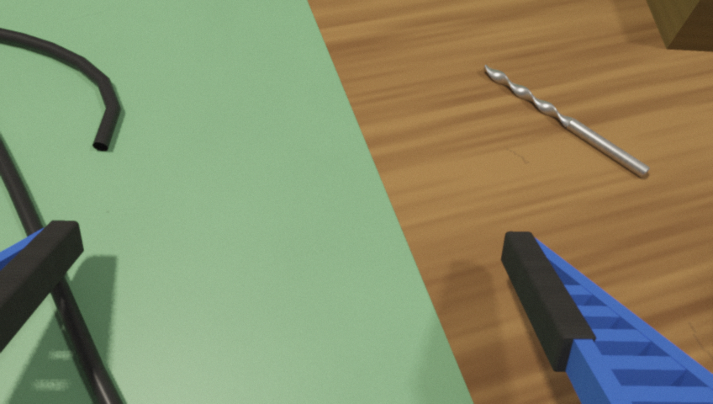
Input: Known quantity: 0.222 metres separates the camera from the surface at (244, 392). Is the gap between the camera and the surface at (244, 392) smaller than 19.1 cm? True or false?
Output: False
